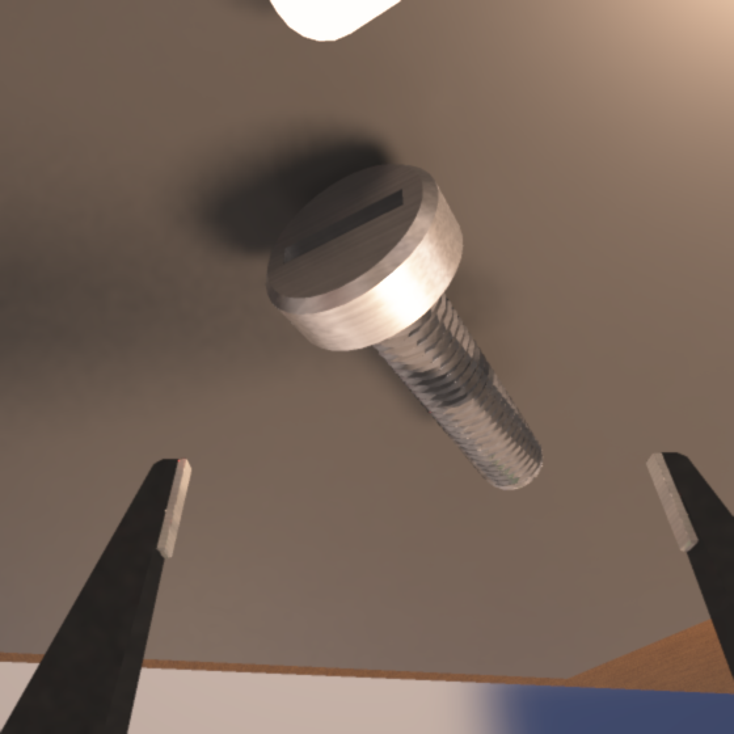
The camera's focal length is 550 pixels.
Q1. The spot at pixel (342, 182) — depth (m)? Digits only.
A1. 0.113

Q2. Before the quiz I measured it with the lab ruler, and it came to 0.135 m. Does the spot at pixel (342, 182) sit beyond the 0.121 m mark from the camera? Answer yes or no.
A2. yes

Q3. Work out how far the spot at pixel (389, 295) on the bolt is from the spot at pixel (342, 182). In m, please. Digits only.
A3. 0.041

